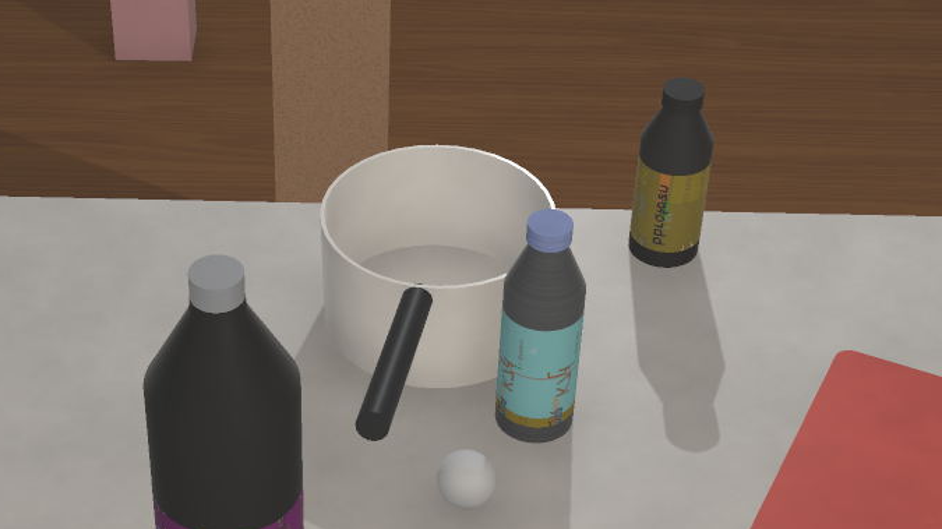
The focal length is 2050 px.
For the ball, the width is 4 cm.
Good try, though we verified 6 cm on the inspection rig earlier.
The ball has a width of 6 cm.
